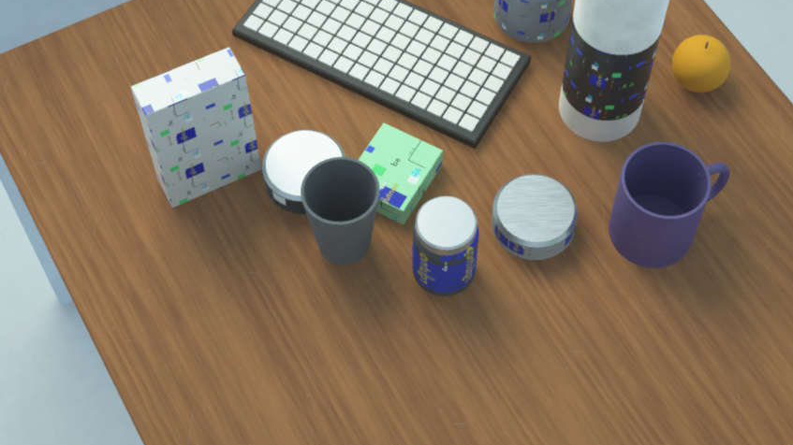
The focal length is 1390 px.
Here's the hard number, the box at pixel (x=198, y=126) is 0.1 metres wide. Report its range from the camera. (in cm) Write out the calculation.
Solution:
True size ≈ 10.0 cm (from the question)
Endpoints: (149, 147), (250, 107)
Size in the image = √((250 − 149)² + (147 − 107)²) = 109 px
Depth = focal length × true size ÷ size in the image = 1390 × 10.0 ÷ 109 = 127.5 cm
